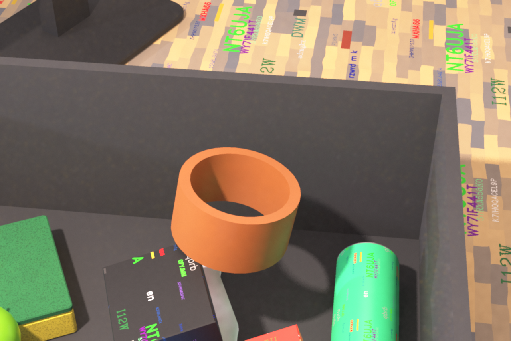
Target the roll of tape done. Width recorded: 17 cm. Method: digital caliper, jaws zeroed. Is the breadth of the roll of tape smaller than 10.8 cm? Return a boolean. False
